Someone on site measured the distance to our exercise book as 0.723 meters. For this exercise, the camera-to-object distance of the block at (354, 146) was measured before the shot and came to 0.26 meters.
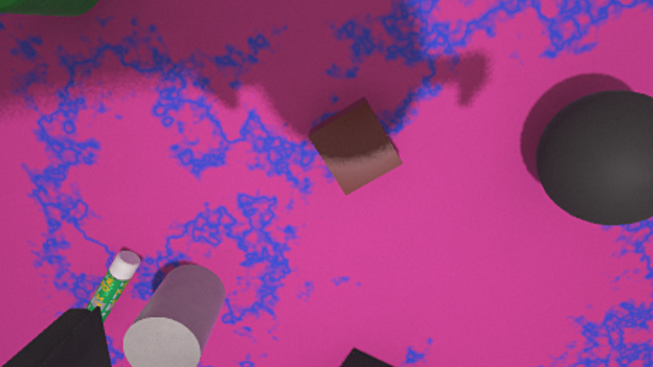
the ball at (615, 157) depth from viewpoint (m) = 0.208
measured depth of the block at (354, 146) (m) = 0.26
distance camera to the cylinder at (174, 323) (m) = 0.257
